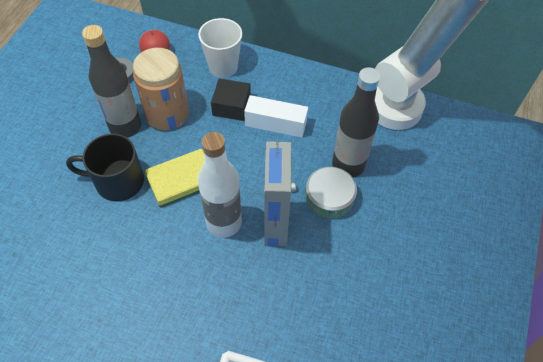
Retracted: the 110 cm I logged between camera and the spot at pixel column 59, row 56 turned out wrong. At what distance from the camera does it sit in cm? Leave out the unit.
112.4
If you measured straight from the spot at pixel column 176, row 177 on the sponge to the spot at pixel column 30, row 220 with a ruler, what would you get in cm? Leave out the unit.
25
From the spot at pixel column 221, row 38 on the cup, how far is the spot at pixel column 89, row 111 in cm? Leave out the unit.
28.8
